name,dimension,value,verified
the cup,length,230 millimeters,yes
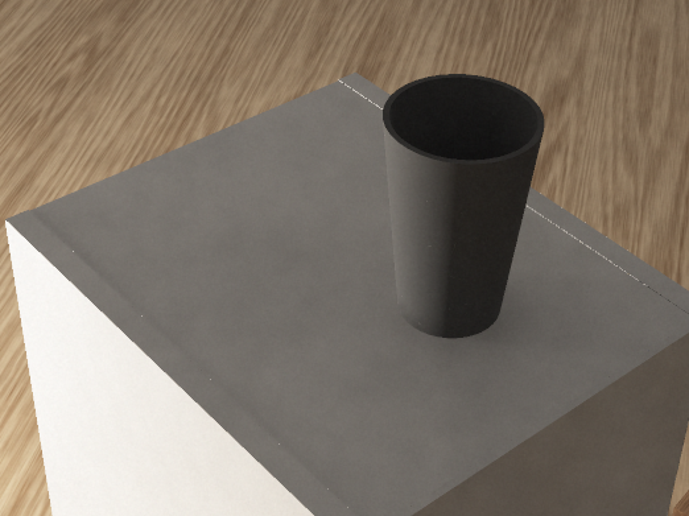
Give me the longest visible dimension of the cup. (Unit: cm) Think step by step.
Actual size ≈ 23.0 cm, as given
There's nothing to calculate: the length is 23.0 cm.
